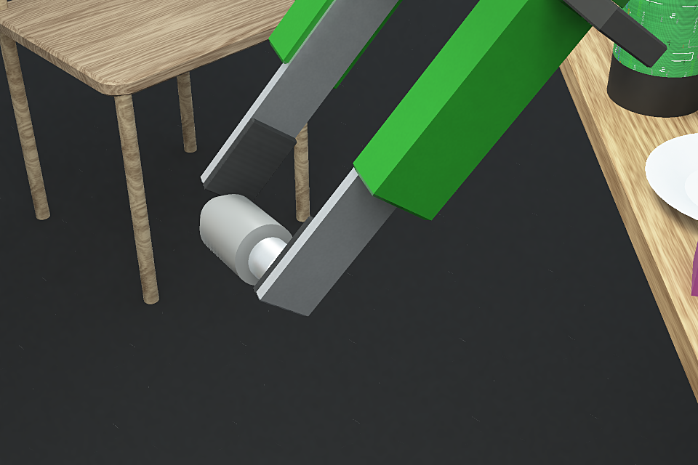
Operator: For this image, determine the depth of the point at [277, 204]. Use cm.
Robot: 222.7 cm
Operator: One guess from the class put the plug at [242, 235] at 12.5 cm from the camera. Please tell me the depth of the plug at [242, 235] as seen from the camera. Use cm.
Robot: 29.1 cm
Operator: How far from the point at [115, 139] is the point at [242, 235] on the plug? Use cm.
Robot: 222.2 cm
